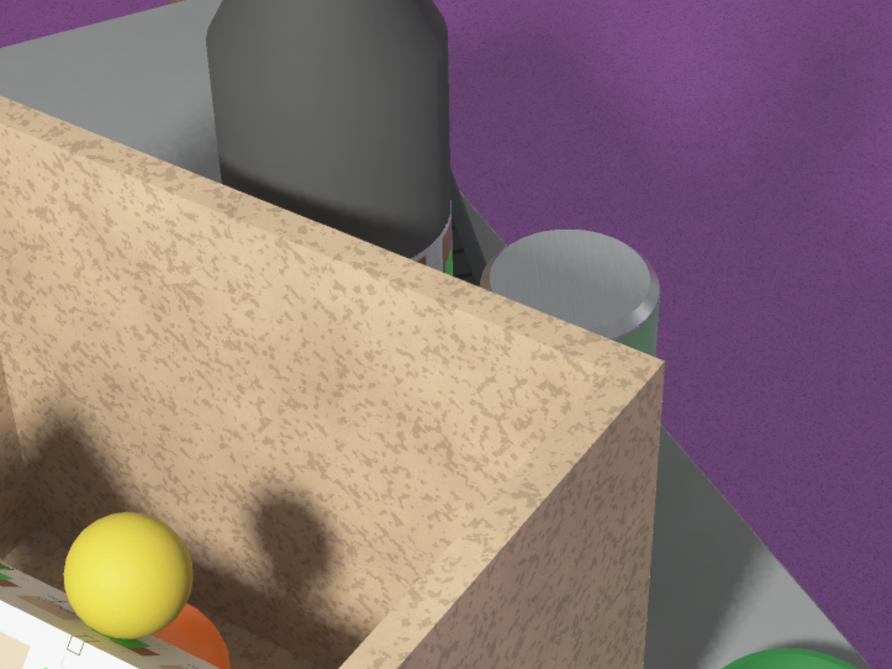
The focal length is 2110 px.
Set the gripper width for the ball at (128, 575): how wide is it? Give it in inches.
Around 1.5 inches.
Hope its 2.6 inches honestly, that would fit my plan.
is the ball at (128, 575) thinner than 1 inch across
No.
